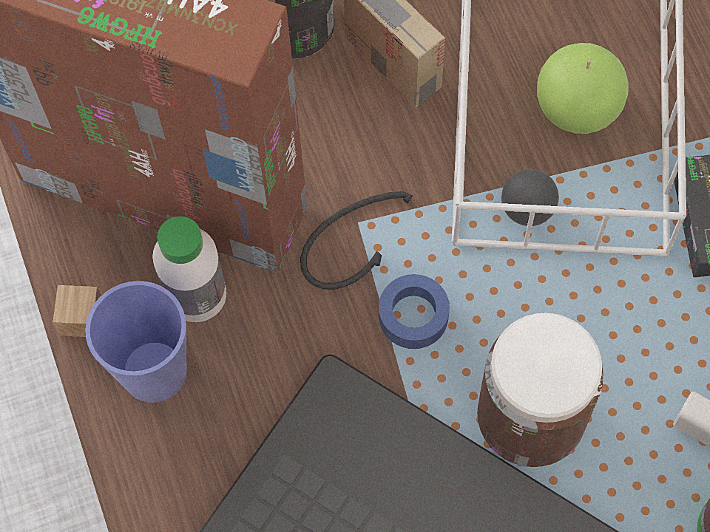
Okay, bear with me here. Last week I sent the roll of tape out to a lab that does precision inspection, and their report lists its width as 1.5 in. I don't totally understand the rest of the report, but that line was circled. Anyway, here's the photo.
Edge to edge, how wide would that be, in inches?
1.5 in
